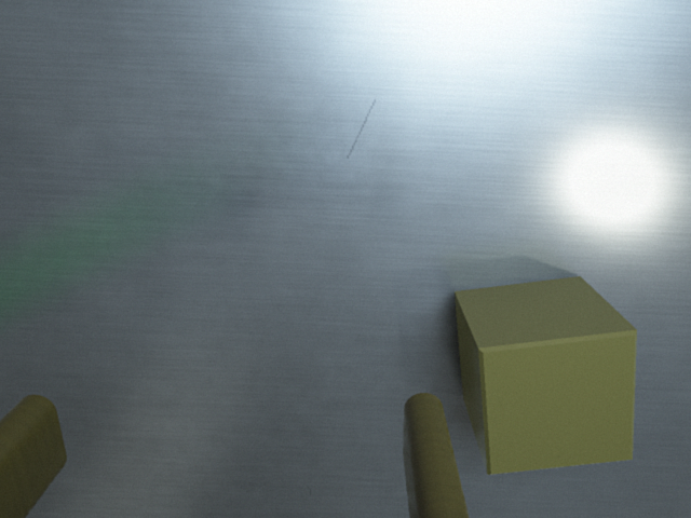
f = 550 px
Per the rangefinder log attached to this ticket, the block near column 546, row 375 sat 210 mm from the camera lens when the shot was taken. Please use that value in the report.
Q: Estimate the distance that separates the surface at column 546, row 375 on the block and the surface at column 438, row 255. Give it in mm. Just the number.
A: 74
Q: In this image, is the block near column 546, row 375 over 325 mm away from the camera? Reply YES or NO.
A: NO
